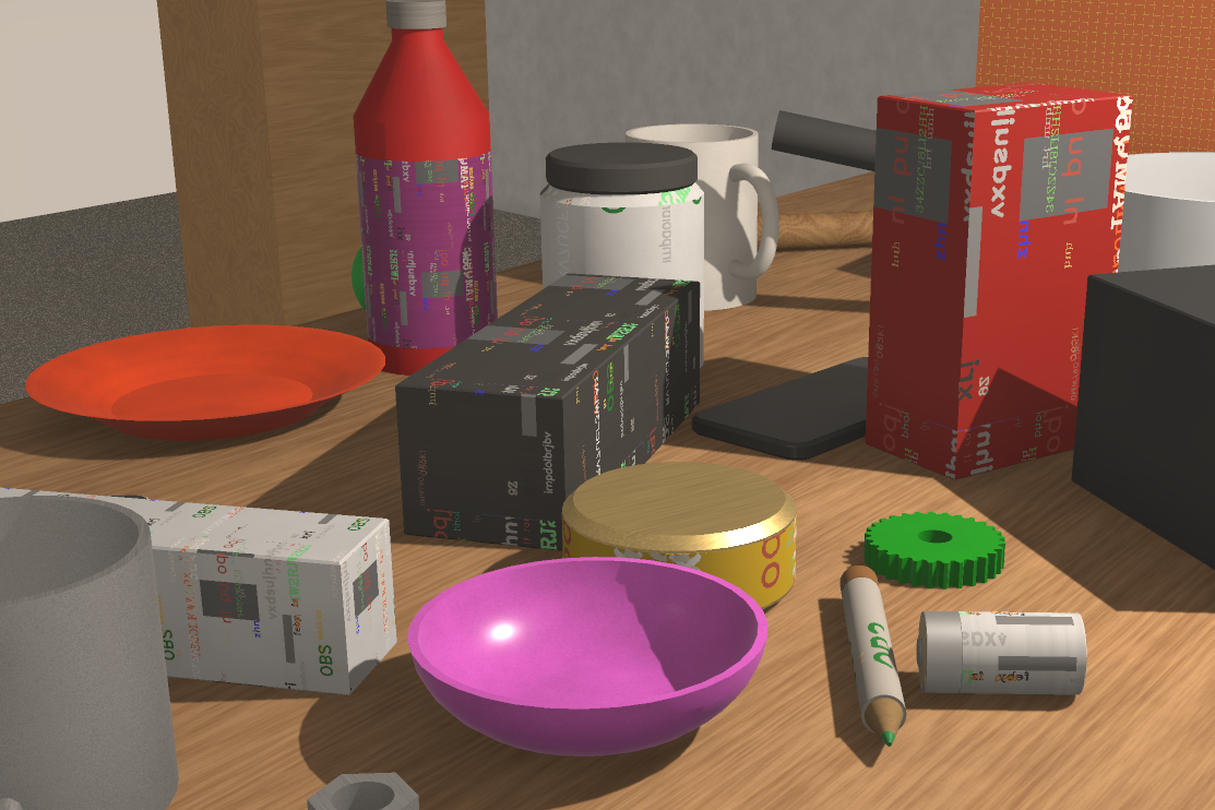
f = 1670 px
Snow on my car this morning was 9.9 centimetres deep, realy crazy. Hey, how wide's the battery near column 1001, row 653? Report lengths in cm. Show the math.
Depth ≈ 52.5 cm
Endpoints: (1000, 693), (1001, 613)
Size in the image = √((1001 - 1000)² + (693 - 613)²) = 80 px
Real size = depth × size in the image / focal length = 52.5 × 80 / 1670 = 2.5 cm
